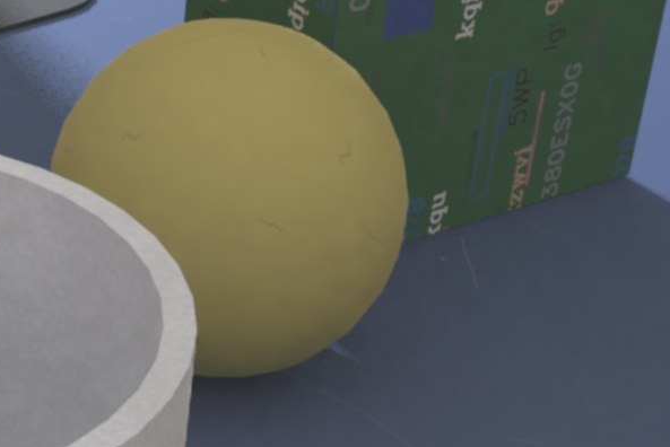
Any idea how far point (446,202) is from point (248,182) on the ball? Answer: About 8.9 cm apart.
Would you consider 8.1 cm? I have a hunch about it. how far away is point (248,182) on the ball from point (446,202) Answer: Roughly 8.9 cm in a straight line.
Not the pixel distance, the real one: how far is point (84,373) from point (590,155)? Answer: Close to 20.6 cm.
